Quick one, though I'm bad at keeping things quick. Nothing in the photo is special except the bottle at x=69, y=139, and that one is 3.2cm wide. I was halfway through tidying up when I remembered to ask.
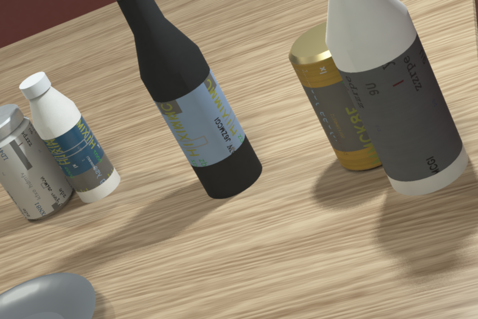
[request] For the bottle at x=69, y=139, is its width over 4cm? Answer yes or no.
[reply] No.
